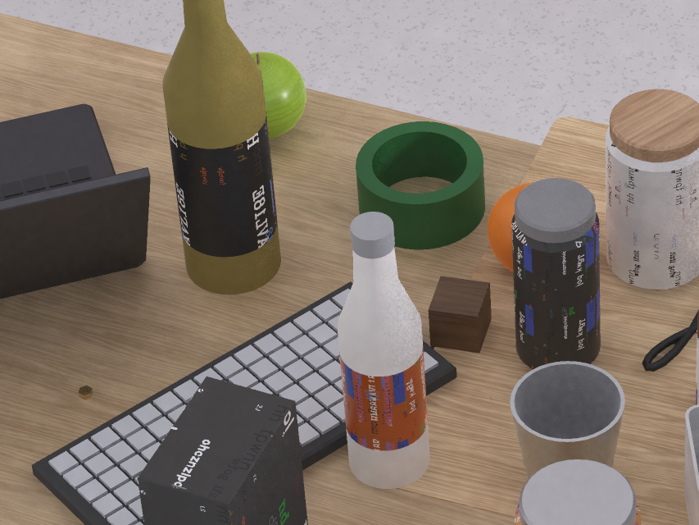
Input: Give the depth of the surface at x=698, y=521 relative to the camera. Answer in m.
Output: 2.18 metres.
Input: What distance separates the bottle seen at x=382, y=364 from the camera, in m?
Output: 2.21 metres.
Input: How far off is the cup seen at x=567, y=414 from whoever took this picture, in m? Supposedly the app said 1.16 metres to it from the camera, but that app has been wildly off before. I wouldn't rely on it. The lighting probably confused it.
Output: 2.28 metres.
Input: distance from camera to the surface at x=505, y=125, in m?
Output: 3.57 metres.
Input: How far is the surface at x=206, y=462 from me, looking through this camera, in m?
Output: 2.1 metres.
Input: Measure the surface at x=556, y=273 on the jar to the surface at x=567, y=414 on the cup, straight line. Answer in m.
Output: 0.1 metres.
